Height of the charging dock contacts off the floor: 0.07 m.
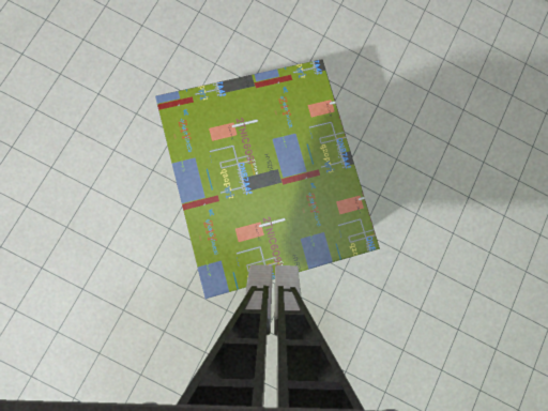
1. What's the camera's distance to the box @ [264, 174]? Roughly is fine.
0.19 m.
